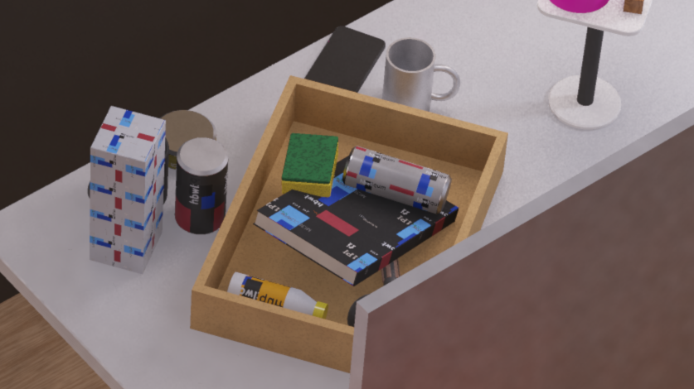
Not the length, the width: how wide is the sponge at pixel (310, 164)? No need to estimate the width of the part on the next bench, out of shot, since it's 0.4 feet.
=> Somewhere near 0.2 feet.
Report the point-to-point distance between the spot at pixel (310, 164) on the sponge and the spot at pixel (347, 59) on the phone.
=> Close to 0.9 feet.
